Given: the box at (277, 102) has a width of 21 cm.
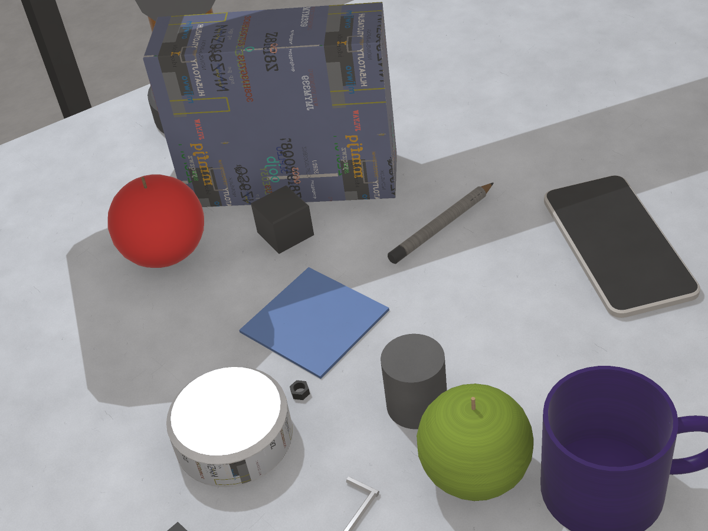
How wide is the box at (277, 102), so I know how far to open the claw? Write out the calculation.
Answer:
Actual size ≈ 21.0 cm (given)
There's nothing to calculate: the width is 21.0 cm.
